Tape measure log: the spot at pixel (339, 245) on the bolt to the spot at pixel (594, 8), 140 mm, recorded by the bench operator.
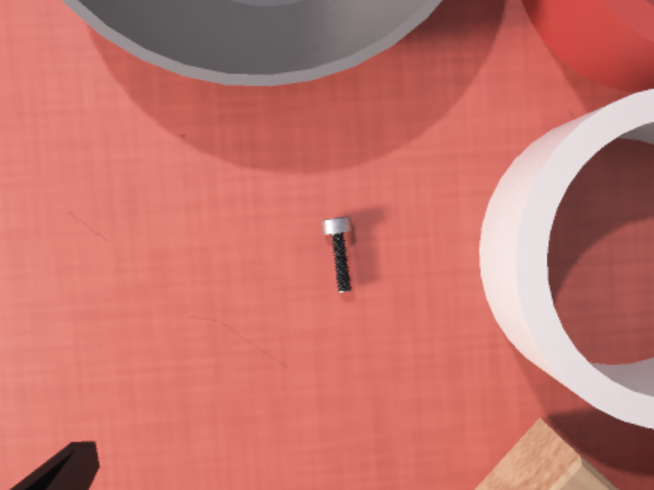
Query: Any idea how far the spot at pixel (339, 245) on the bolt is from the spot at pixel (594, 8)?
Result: 140 mm.
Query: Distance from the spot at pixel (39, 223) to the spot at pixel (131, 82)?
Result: Around 74 mm.
